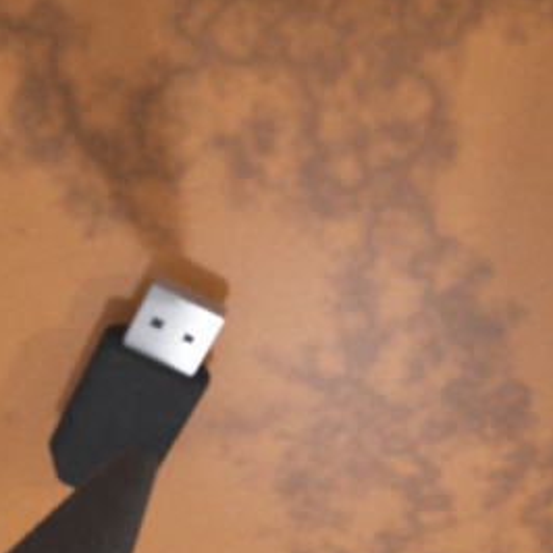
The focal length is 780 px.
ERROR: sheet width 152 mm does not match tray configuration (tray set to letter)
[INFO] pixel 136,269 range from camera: 125 mm
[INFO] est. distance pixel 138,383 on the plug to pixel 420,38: 65 mm
